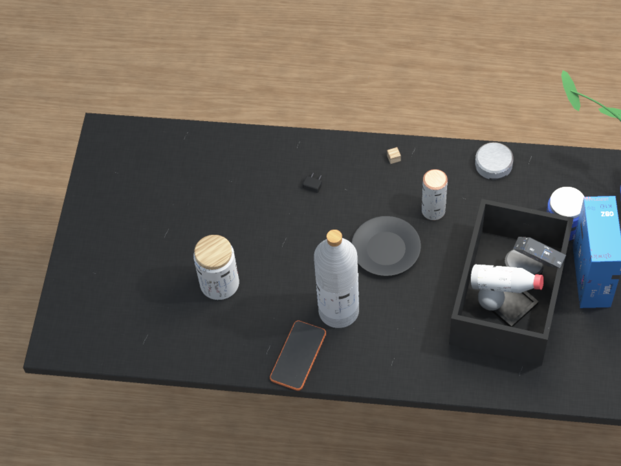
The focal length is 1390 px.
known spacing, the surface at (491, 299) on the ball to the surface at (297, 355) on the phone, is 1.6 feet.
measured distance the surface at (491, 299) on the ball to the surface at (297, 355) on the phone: 1.6 feet
